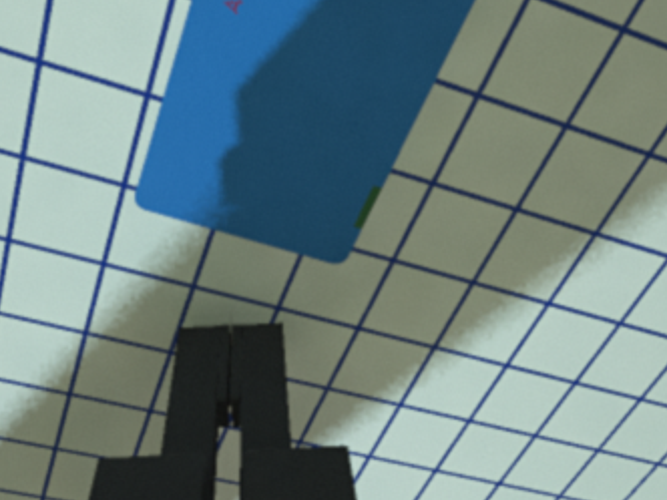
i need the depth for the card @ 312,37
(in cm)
12.8
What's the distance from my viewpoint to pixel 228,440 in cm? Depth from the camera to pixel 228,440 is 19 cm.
19
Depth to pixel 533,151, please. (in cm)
15
